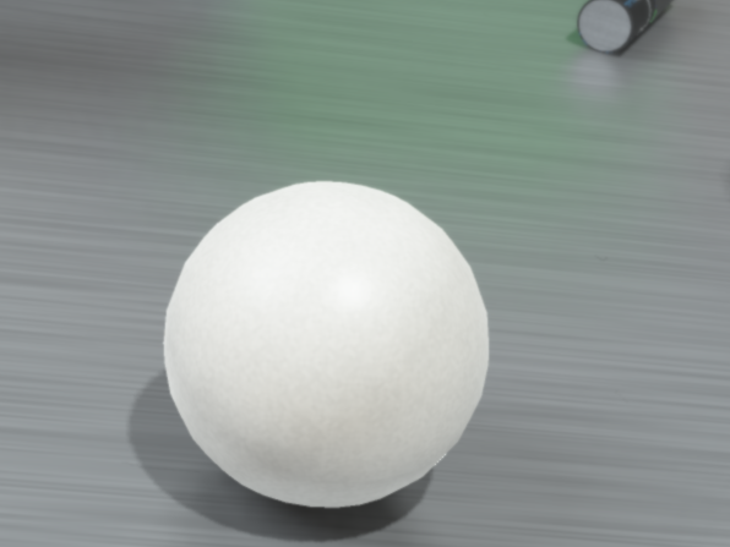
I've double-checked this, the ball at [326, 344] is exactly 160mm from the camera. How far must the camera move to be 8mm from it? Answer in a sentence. That would be 152mm.
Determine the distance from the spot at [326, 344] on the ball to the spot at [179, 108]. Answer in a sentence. The spot at [326, 344] on the ball and the spot at [179, 108] are 123mm apart.
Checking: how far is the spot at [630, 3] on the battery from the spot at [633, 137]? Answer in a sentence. The straight-line distance between the spot at [630, 3] on the battery and the spot at [633, 137] is 46mm.
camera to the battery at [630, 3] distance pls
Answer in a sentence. The distance from the camera to the battery at [630, 3] is 326mm.
